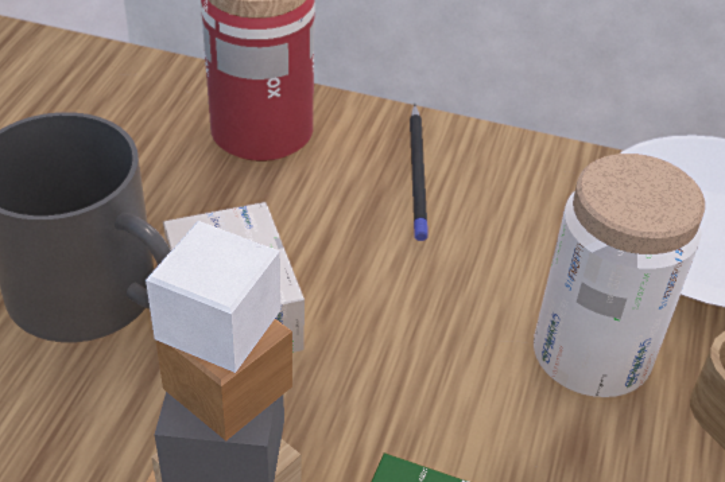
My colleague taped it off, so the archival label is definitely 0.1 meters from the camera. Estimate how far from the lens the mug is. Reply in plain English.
Roughly 0.57 meters.
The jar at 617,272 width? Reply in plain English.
Looks like 0.07 meters.
